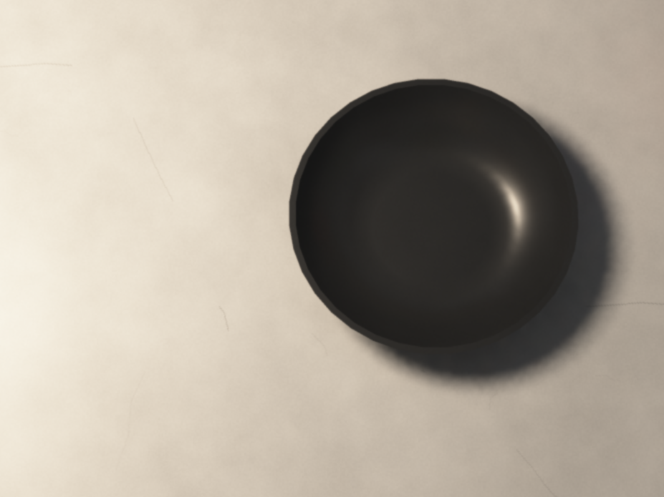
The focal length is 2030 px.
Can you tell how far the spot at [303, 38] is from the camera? About 960 millimeters.
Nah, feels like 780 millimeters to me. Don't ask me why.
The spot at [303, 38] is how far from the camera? About 960 millimeters.
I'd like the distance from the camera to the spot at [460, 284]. About 922 millimeters.
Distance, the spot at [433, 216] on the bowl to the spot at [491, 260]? About 34 millimeters.
